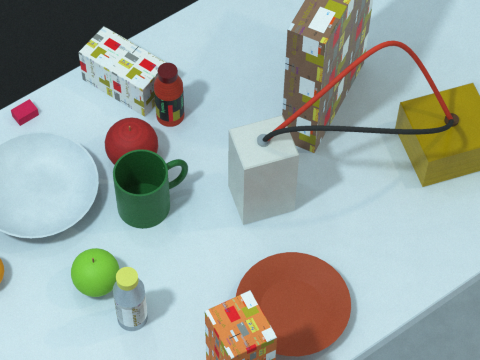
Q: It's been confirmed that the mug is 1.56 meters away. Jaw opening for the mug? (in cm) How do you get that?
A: Depth ~ 156.0 cm (from the question)
Endpoints: (113, 181), (169, 196)
Apparent size = sqrt((169 - 113)**2 + (196 - 181)**2) = 58 px
Focal length ~ 1340 px
Actual size = depth * apparent size / focal length = 156.0 * 58 / 1340 = 6.8 cm
